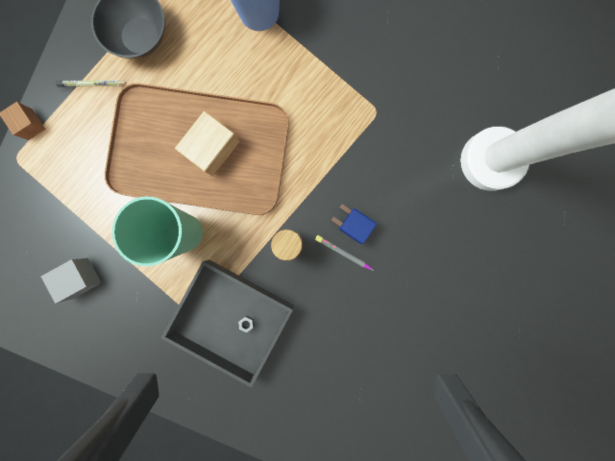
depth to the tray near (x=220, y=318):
42.9 centimetres
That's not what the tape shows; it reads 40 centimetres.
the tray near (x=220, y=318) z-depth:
40 centimetres
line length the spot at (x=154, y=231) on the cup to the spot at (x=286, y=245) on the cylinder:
17.5 centimetres
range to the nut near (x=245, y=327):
39.5 centimetres
